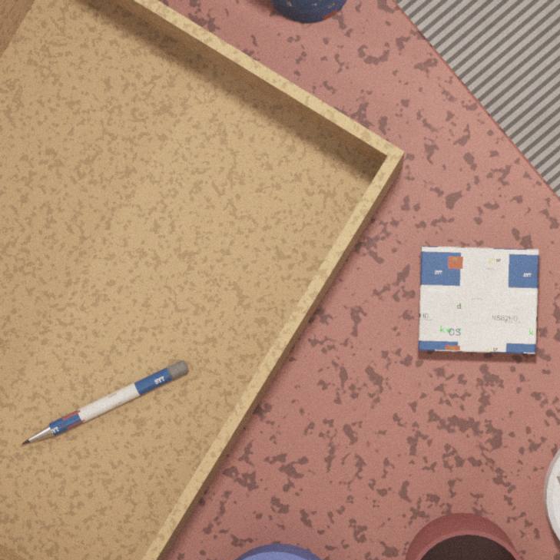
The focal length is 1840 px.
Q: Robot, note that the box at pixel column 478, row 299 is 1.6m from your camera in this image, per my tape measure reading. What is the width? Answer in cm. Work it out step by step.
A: Distance from the camera: about 160.0 cm (as stated)
Edge pixels: (419, 298), (536, 301)
Span in pixels = sqrt((536 - 419)^2 + (301 - 298)^2) = 117 px
True span = distance from the camera * span in pixels / focal length = 160.0 * 117 / 1840 = 10.2 cm
